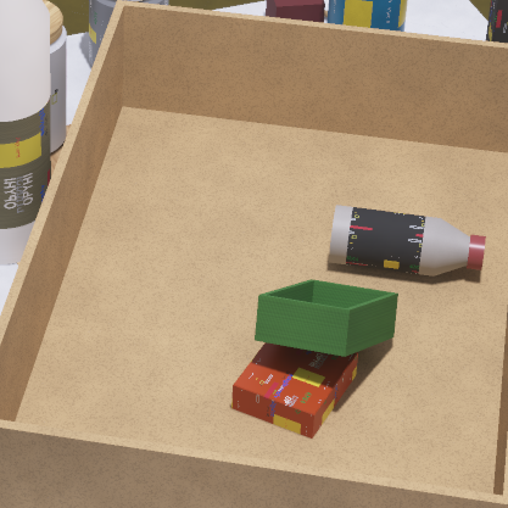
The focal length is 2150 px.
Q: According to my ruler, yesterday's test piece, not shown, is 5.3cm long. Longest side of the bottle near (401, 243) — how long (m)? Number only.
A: 0.13
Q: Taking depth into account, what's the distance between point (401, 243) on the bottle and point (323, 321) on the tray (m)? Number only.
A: 0.18
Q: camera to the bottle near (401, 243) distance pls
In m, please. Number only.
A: 1.87
